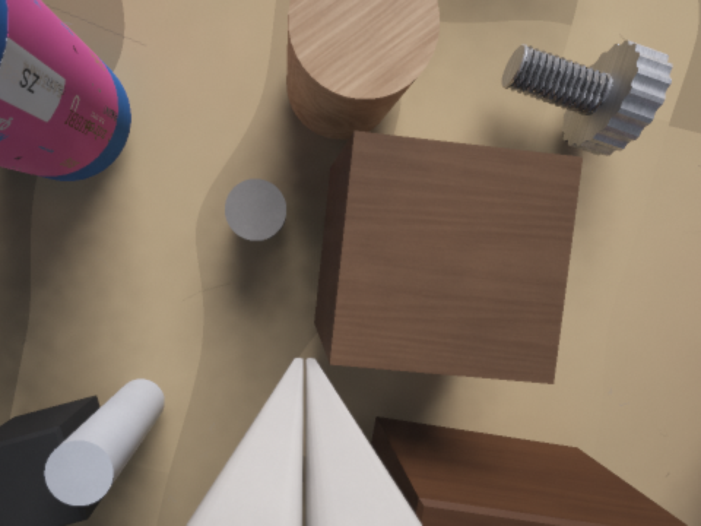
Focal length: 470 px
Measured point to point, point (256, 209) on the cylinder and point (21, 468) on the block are 4.6 inches apart.
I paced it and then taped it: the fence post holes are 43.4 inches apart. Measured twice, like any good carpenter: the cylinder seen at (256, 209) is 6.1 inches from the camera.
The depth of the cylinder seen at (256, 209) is 6.1 inches.
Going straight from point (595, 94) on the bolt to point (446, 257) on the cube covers 3.8 inches.
